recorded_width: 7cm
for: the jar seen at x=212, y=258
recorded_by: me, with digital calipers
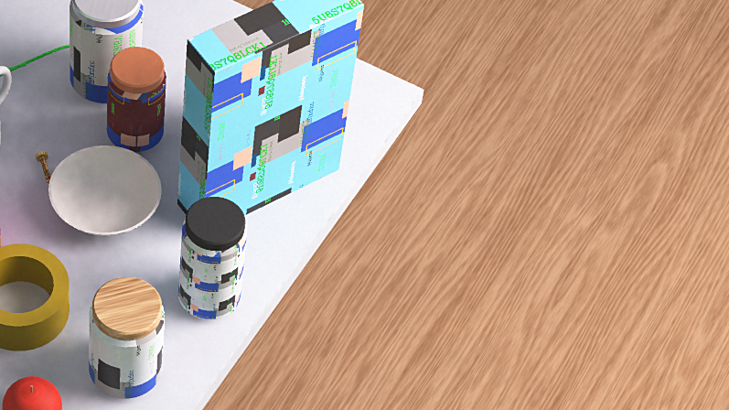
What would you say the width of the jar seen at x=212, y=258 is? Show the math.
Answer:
Real size: about 7.0 cm (from the question)
There's nothing to calculate: the width is 7.0 cm.
